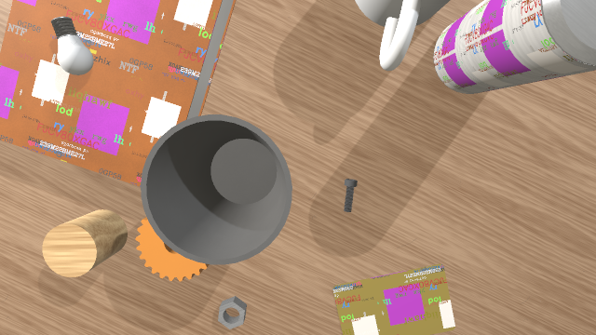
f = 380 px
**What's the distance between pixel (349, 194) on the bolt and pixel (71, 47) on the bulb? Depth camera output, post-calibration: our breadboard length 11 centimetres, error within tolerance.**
20.3 centimetres.

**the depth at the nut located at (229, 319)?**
29.3 centimetres.

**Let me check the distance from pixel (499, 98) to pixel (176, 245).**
24 centimetres.

